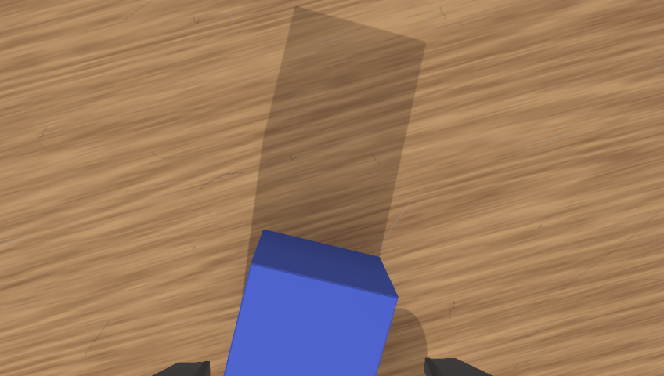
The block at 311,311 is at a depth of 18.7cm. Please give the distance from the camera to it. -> The depth is 18.7cm.
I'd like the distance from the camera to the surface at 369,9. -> Depth: 22.3cm.
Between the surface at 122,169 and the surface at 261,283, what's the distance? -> Straight line: 8.6cm.
